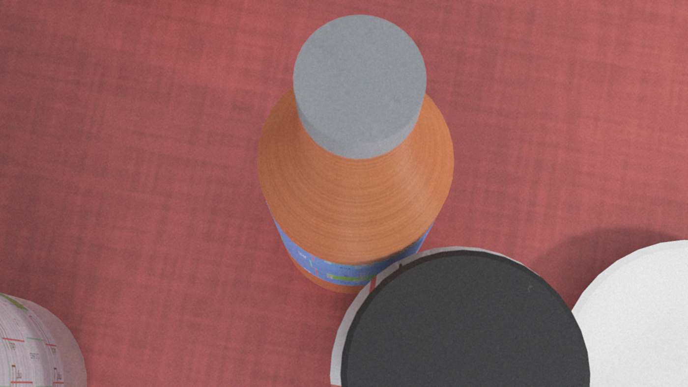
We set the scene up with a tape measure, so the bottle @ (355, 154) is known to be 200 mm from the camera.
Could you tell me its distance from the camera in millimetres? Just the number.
200
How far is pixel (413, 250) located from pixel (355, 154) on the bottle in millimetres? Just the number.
101
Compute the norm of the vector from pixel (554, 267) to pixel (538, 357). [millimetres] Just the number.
107
